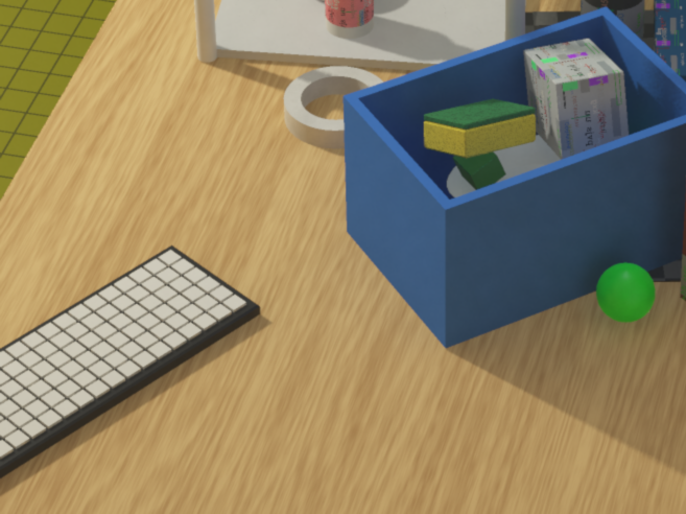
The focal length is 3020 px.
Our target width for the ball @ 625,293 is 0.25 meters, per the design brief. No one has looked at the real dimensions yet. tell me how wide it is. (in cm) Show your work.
Depth ≈ 288.4 cm
Endpoints: (596, 293), (655, 293)
Apparent span = 655 − 596 = 59 px
Real span = depth × apparent span / focal length = 288.4 × 59 / 3020 = 5.6 cm
